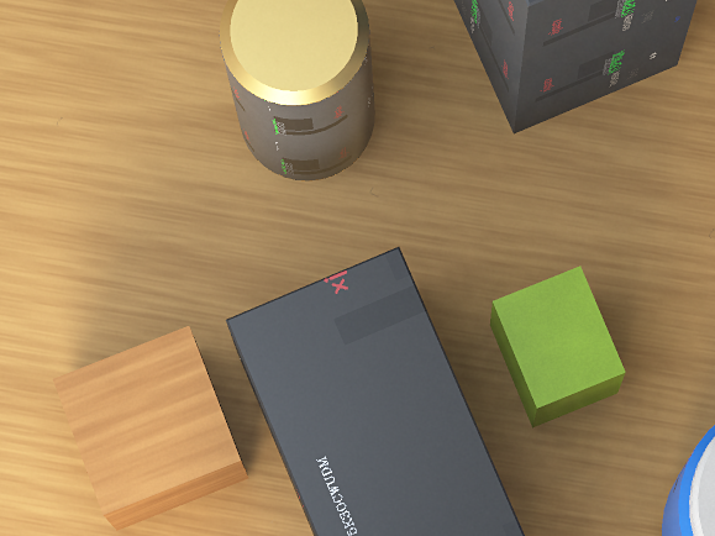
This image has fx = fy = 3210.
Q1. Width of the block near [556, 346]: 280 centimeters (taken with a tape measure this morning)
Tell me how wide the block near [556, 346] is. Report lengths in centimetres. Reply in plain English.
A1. That 280 centimeters doesn't fit this picture. I'd estimate 3.9 centimeters.

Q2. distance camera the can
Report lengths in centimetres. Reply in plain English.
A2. The camera is 112.7 centimeters from the can.

